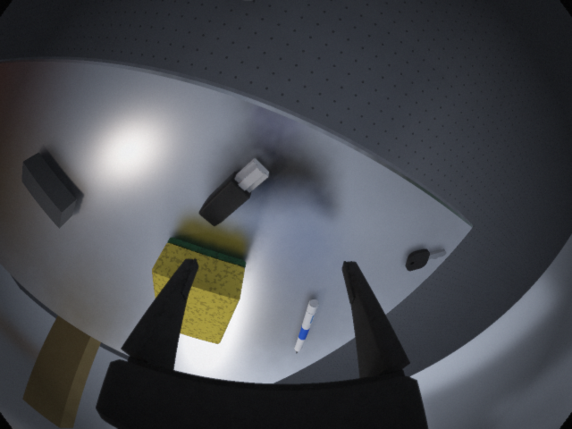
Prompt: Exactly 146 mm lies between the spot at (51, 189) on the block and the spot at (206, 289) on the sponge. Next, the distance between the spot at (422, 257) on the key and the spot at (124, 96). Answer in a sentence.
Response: I get 222 mm.

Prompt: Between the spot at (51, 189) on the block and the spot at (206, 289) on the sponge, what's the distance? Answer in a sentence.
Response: The answer is 146 mm.

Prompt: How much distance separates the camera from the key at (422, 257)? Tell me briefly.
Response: 142 mm from the camera.

